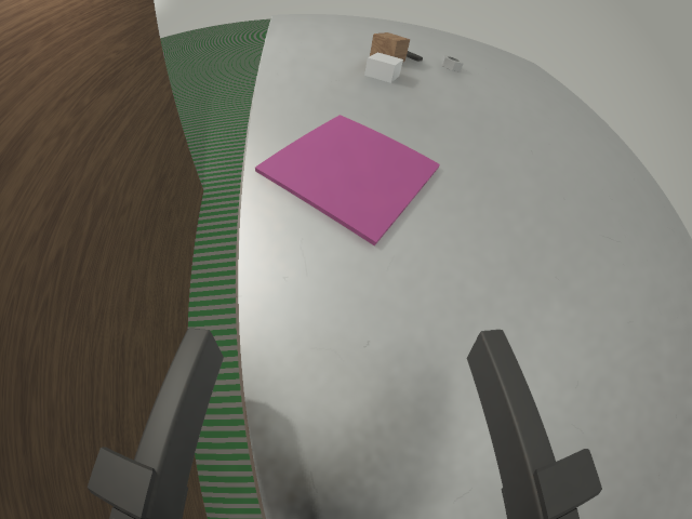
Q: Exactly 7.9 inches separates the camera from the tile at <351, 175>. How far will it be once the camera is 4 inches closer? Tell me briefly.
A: That would be 3.9 inches.
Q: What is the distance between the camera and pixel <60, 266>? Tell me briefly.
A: 11.1 inches.
